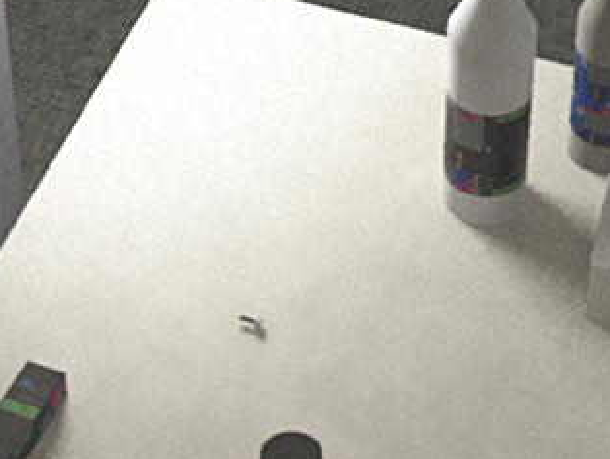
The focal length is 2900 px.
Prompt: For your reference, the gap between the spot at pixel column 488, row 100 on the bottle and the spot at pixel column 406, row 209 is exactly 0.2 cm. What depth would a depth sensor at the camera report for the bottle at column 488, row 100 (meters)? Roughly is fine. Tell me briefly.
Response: Looks like 2.9 meters.

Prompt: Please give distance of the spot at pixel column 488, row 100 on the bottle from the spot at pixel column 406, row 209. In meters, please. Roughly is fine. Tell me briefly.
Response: I think there's been a mix-up: it looks like 0.2 meters, not 0.2 cm.

